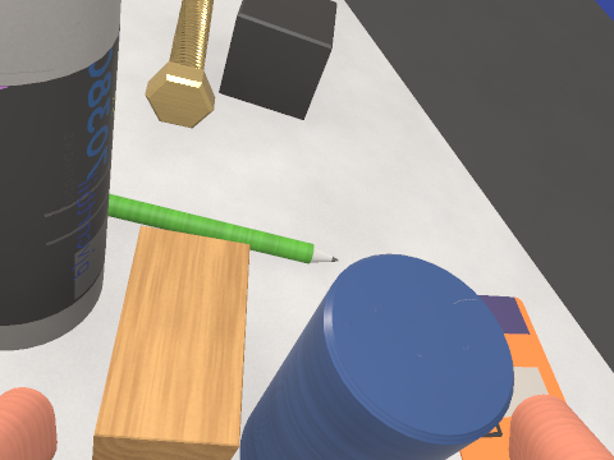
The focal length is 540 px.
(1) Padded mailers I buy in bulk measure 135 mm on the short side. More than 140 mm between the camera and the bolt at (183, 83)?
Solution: Yes.
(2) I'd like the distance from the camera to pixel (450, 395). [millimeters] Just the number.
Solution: 102
